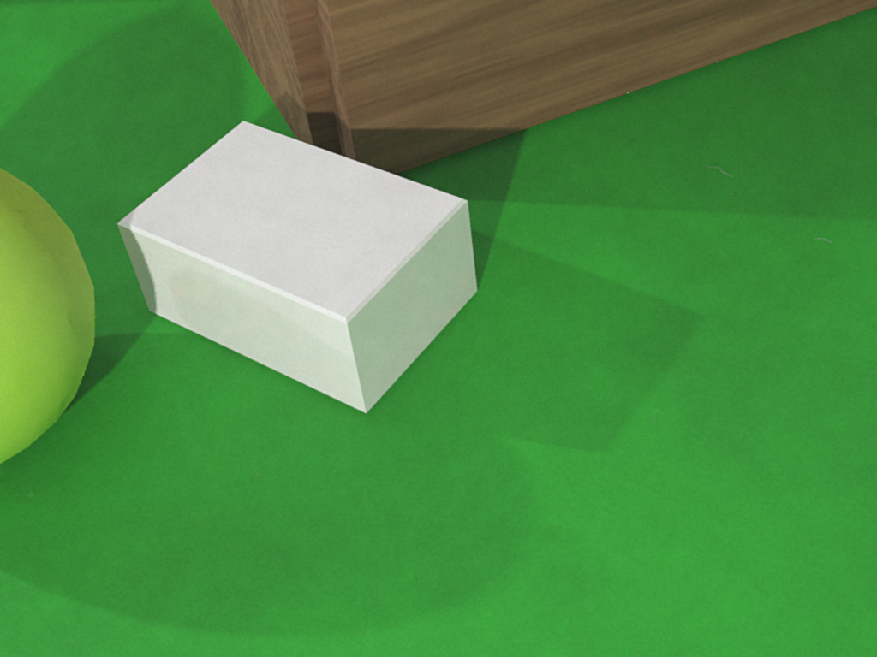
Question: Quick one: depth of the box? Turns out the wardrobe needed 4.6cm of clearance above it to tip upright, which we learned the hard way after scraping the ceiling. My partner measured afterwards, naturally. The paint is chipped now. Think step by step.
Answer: Physical span ≈ 7.8 cm
Opposite edges: (162, 186), (448, 321)
Apparent span = √((448 - 162)² + (321 - 186)²) = 316 px
Focal length ≈ 1230 px
Depth = focal length × physical span / apparent span = 1230 × 7.8 / 316 = 30.4 cm
